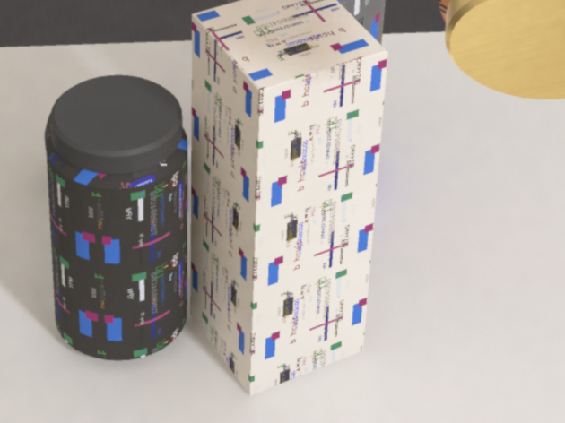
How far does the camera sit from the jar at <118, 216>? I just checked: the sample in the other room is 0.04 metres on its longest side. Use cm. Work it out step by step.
Real span ≈ 15.3 cm
Opposite edges: (117, 75), (117, 359)
Apparent span = 359 − 75 = 284 px
Focal length ≈ 1870 px
Distance from the camera = focal length × real span / apparent span = 1870 × 15.3 / 284 = 100.7 cm
